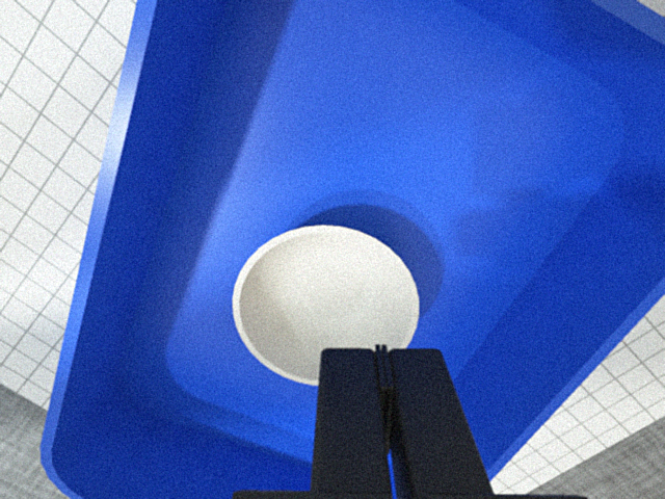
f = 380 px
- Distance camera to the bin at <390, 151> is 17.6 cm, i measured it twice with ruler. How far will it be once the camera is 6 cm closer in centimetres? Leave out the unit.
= 11.6
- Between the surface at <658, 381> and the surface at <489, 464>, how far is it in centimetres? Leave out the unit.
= 13.4
